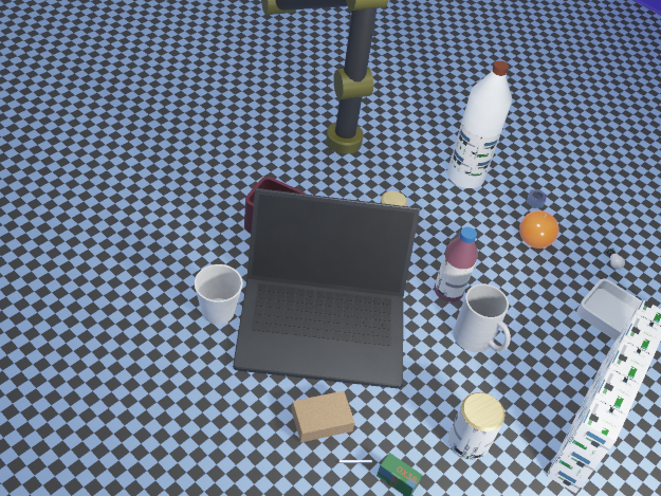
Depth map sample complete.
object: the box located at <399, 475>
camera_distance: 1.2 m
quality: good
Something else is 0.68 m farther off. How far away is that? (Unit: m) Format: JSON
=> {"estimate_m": 1.88}
